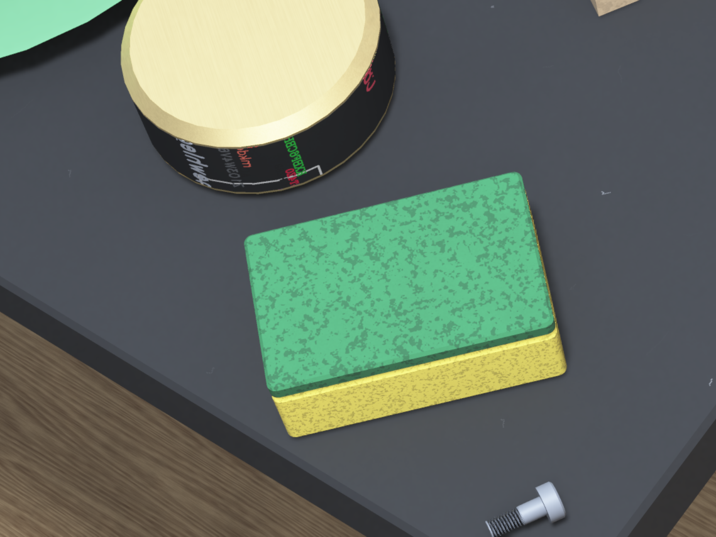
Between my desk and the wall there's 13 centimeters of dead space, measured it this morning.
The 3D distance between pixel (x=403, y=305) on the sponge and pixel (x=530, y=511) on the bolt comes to 7 centimeters.
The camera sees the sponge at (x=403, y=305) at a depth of 89 centimeters.
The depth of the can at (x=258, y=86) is 94 centimeters.
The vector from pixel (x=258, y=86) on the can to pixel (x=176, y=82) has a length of 3 centimeters.
